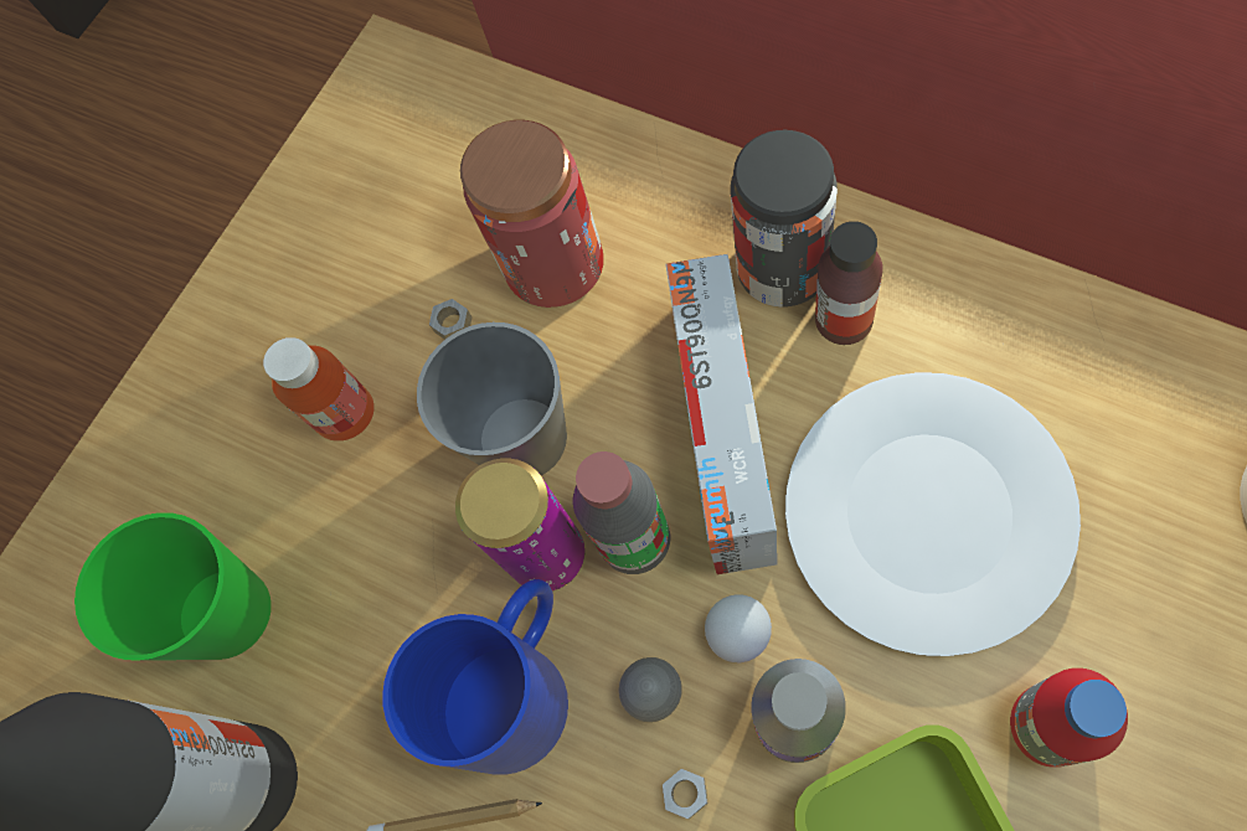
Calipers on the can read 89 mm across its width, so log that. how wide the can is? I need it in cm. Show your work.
Real size = 8.9 cm (given)
No estimate is needed, so the answer is 8.9 cm.
